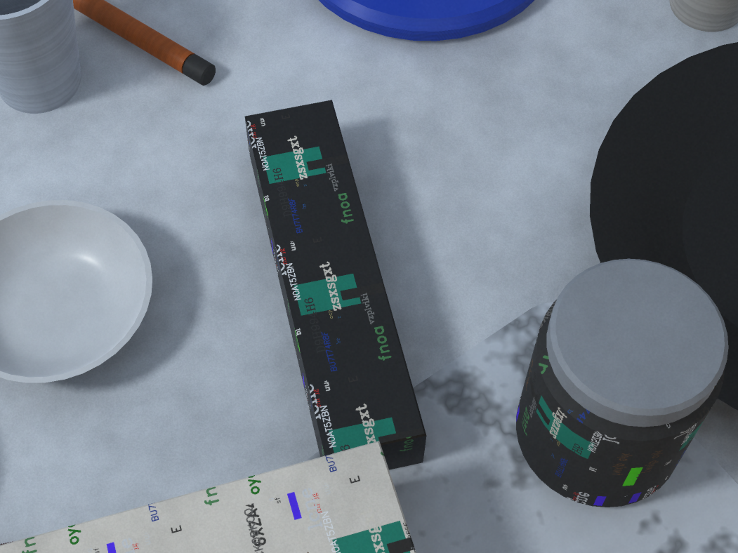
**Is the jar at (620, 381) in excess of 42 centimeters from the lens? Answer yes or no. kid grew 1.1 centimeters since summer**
Yes.

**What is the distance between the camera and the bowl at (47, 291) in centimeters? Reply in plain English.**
About 64 centimeters from the camera.

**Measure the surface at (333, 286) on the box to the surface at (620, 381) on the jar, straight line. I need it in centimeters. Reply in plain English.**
~16 centimeters

